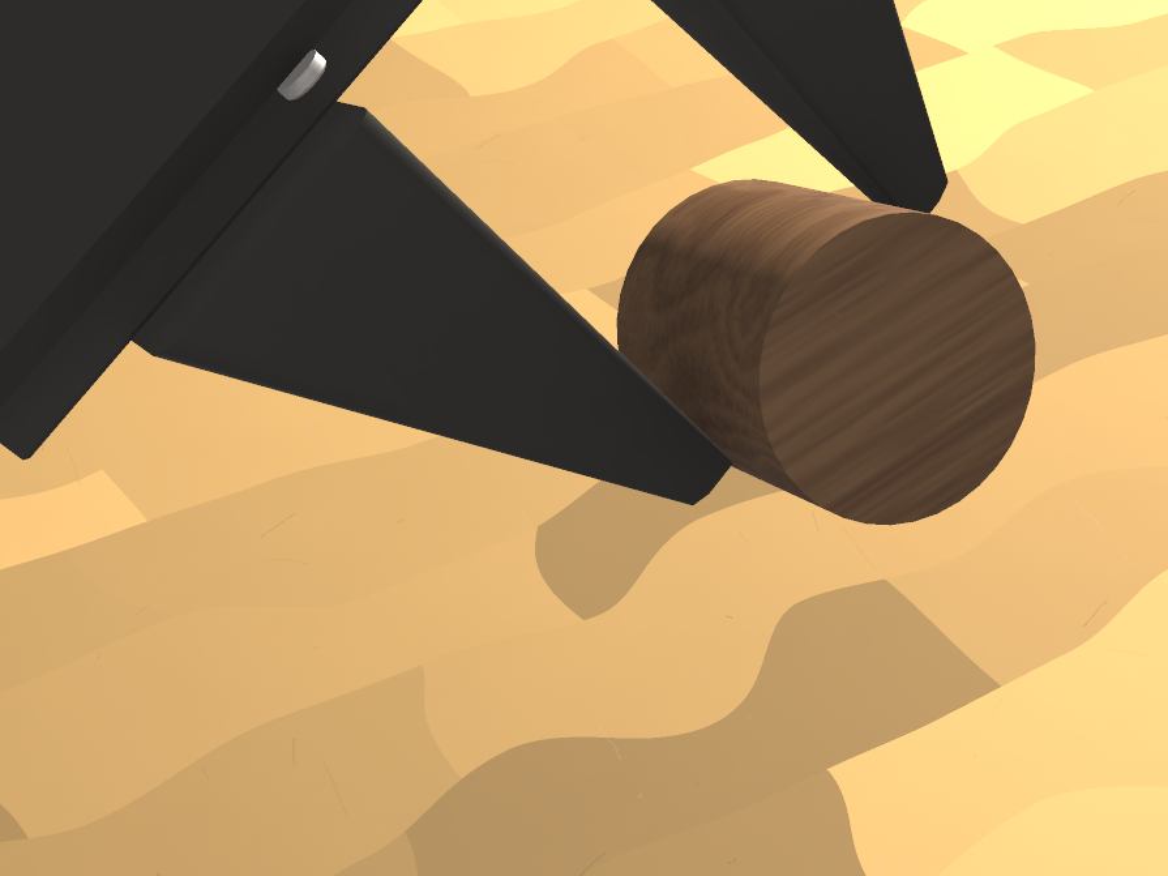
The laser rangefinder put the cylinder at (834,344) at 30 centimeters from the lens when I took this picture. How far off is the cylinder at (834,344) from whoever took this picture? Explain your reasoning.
Depth ≈ 30.0 cm (from the question)
So the depth is 30.0 cm.
